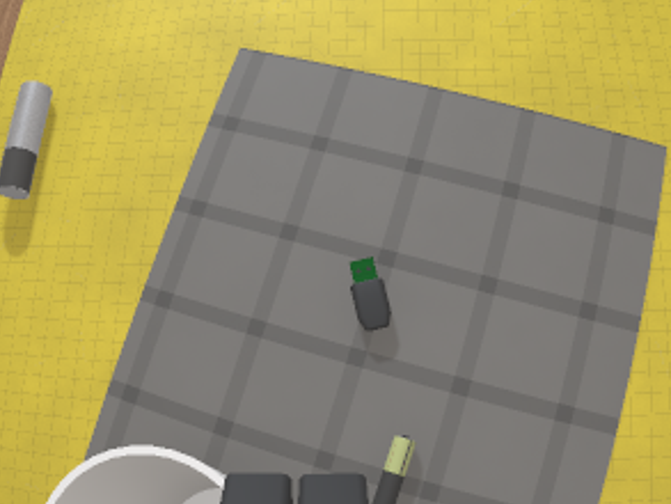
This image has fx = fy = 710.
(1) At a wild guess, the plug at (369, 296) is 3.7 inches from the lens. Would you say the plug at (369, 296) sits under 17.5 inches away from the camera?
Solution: yep
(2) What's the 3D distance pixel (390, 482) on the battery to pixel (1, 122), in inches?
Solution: 12.6
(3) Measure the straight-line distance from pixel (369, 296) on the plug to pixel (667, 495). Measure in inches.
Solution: 7
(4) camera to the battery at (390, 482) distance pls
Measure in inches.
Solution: 12.4
